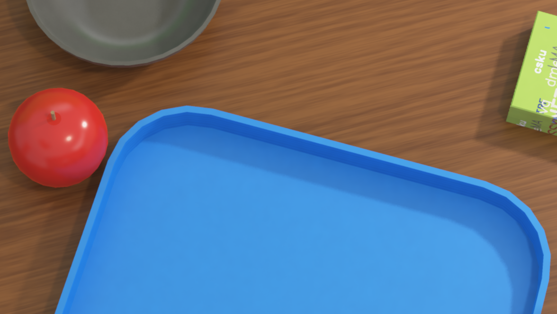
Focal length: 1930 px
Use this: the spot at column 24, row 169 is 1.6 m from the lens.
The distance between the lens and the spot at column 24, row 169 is 1.6 m.
